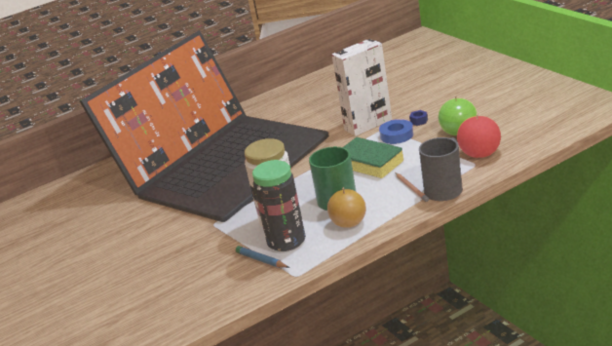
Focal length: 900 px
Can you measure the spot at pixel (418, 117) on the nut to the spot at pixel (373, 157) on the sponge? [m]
around 0.18 meters
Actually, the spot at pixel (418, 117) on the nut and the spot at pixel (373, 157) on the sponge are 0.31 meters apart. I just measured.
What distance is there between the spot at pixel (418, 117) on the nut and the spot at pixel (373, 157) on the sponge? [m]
0.31 meters
